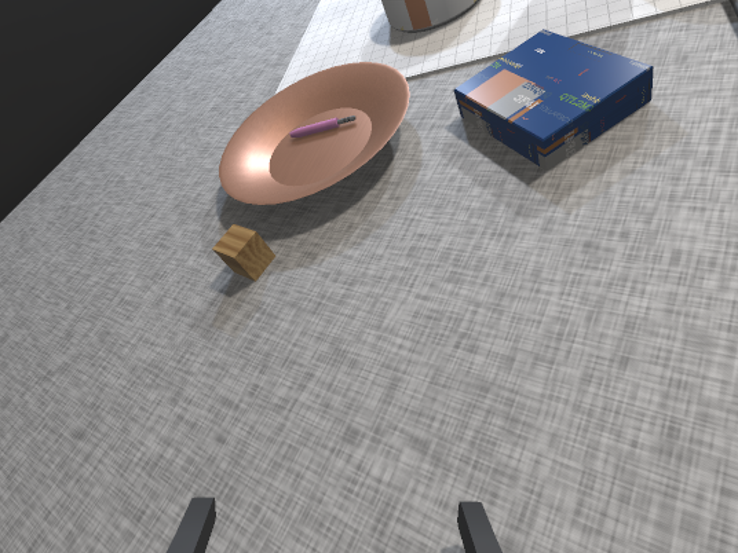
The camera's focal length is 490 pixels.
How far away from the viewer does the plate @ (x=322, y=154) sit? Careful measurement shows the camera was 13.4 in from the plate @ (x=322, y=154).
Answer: 13.4 in
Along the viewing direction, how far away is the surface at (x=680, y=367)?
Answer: 7.2 in
